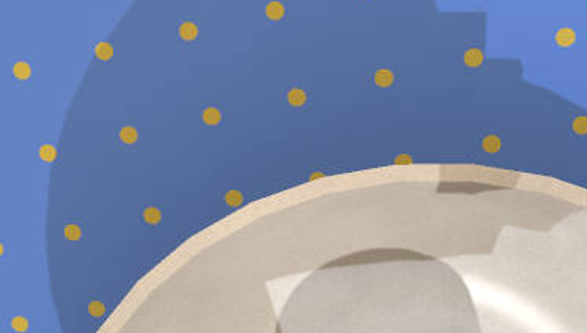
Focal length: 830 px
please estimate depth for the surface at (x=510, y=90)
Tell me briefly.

Close to 17.1 cm.

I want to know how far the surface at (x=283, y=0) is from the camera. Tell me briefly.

About 17 cm from the camera.

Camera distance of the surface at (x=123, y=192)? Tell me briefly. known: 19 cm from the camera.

The depth is 19 cm.

